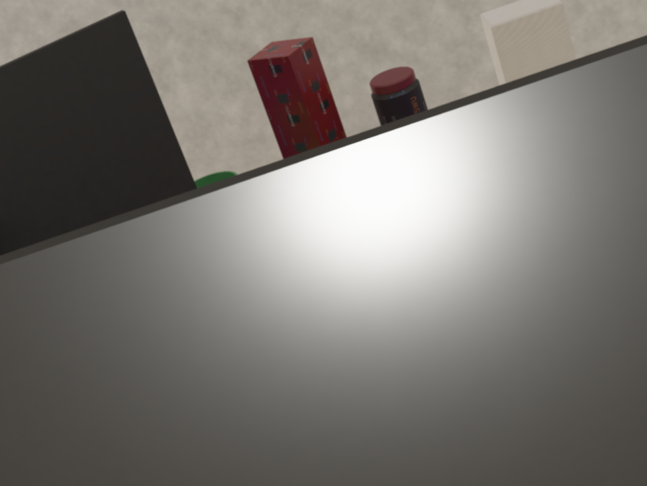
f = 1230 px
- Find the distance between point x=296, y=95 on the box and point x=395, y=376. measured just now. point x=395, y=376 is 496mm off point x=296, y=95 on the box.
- 496mm
